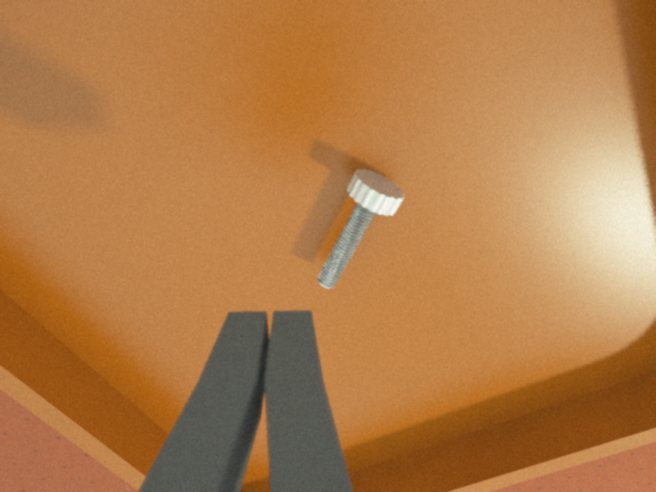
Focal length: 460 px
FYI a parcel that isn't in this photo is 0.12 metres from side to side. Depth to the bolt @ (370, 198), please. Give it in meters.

0.115 metres

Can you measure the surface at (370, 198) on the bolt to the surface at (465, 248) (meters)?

0.042 metres

